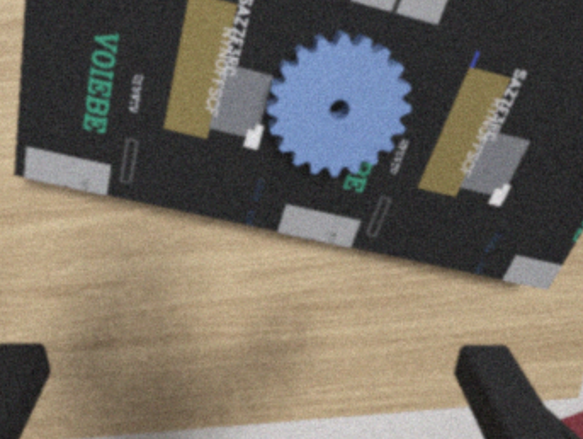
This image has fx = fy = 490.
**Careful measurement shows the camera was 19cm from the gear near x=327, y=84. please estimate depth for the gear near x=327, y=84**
19cm

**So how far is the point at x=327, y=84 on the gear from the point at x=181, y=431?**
About 23.7cm

